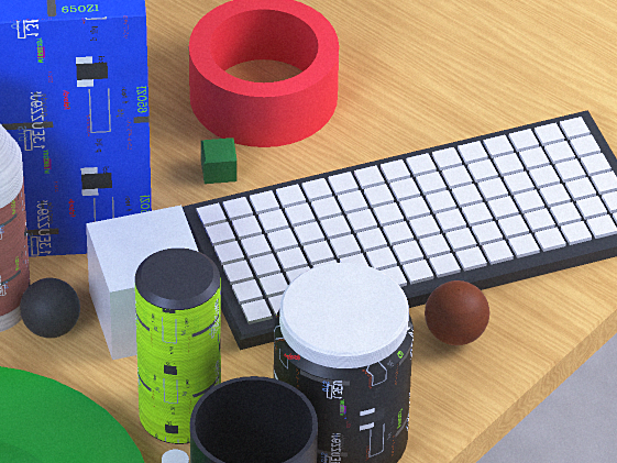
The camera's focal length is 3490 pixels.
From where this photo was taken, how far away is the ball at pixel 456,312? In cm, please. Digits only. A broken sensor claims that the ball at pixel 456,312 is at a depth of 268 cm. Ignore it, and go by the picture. 228
